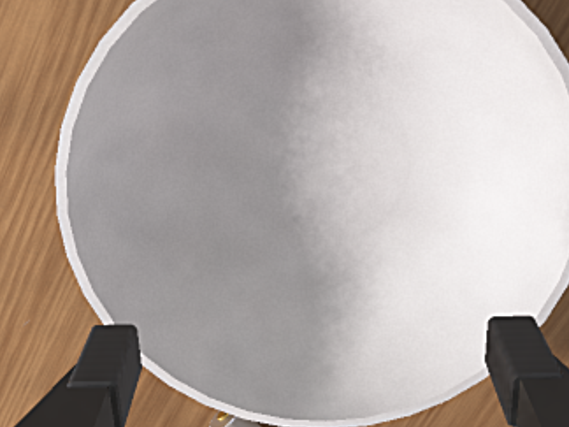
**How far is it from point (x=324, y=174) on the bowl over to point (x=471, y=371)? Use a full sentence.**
Measured in 3D, the distance from point (x=324, y=174) on the bowl to point (x=471, y=371) is 3 inches.

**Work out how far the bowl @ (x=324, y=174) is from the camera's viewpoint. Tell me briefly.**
Measured from the camera, the bowl @ (x=324, y=174) is 9.9 inches away.

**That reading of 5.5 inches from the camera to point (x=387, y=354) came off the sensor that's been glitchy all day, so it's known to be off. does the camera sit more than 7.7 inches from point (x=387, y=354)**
yes

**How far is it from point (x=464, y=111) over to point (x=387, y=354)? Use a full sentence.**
A string stretched from point (x=464, y=111) to point (x=387, y=354) would measure 3.2 inches.

